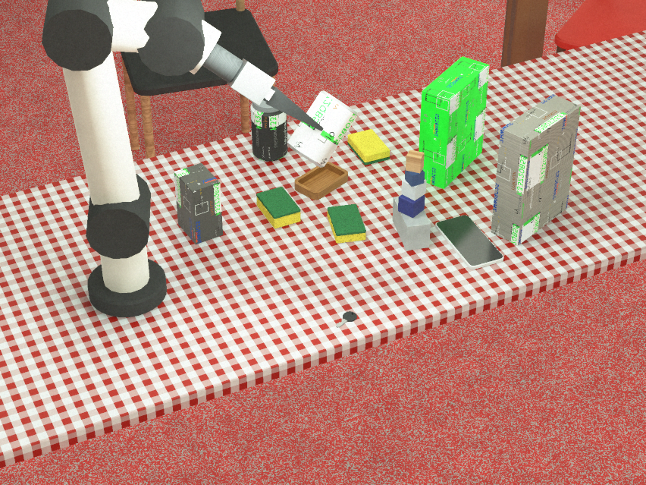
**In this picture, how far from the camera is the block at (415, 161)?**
About 2.46 m

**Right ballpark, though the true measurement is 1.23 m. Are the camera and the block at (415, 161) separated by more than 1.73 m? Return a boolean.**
False

